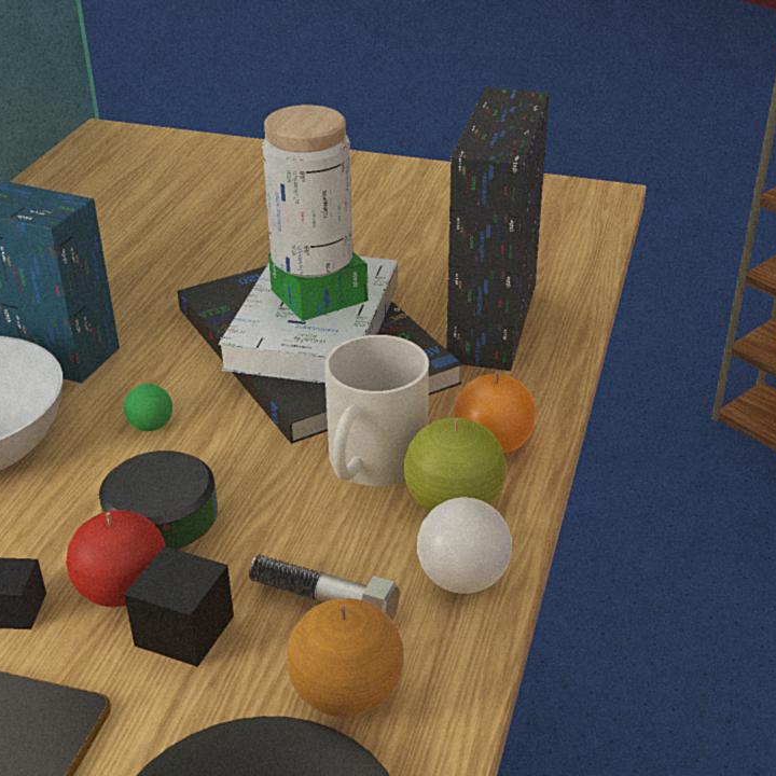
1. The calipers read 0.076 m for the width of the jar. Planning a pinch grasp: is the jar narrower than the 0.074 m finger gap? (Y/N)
N
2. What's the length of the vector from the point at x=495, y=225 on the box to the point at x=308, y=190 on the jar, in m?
0.171
